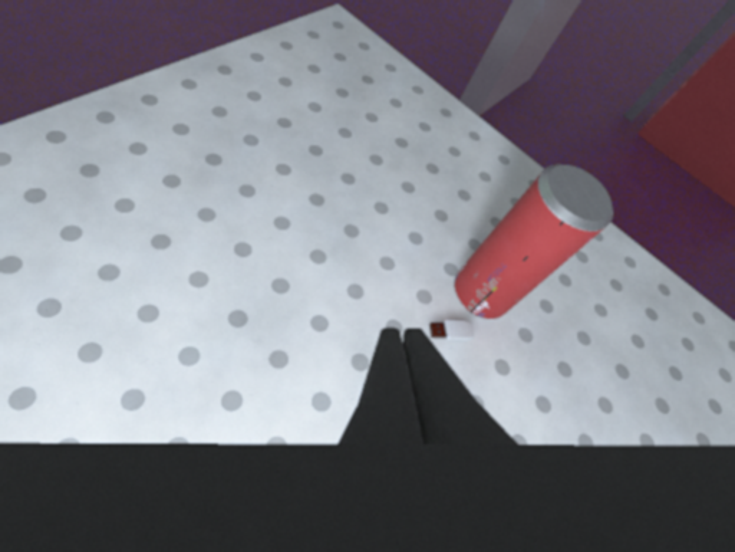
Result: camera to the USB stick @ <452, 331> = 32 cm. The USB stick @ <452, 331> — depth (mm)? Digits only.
320

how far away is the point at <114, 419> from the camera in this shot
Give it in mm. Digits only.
243

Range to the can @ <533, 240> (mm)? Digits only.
267

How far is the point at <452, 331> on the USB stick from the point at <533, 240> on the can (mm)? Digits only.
85

